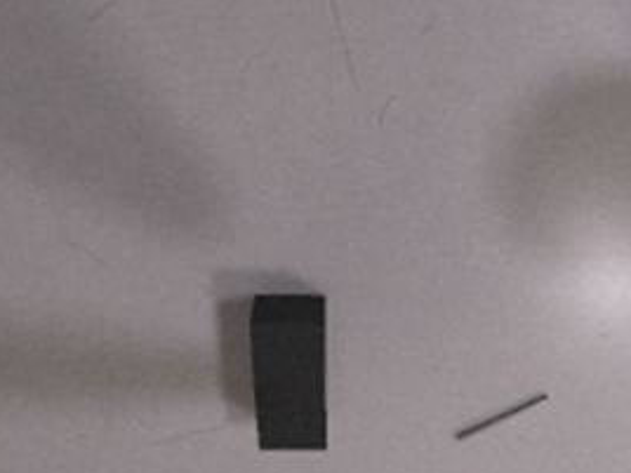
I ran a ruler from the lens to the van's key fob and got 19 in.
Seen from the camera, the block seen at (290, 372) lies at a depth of 8 in.
